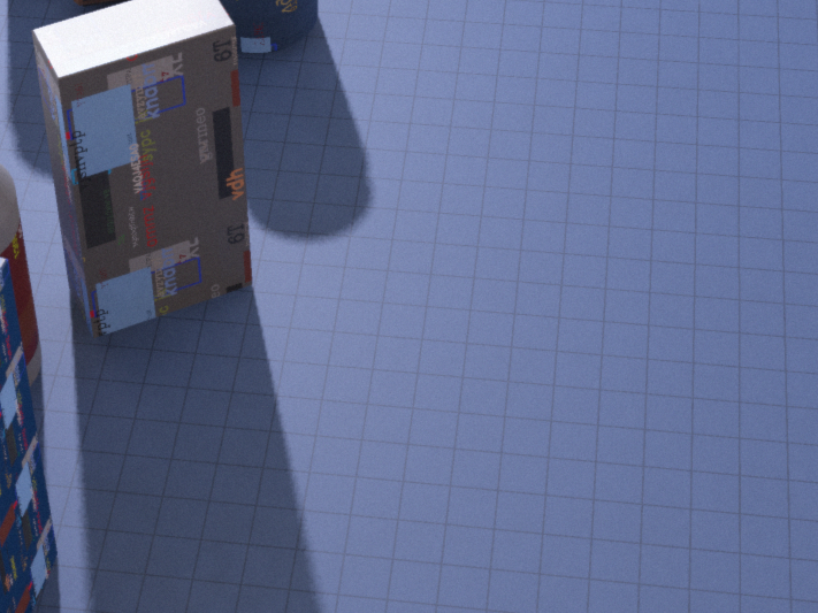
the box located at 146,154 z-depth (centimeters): 106
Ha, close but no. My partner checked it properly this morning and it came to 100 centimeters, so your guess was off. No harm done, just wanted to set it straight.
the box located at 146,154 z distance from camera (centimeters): 100
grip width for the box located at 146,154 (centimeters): 9
